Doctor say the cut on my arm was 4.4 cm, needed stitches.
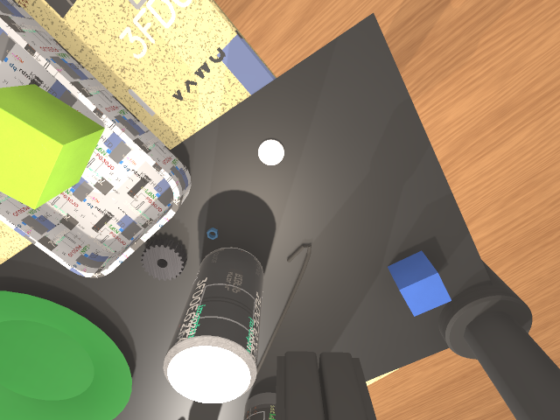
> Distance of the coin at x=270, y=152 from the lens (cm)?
28.6 cm
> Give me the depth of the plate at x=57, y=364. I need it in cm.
39.1 cm
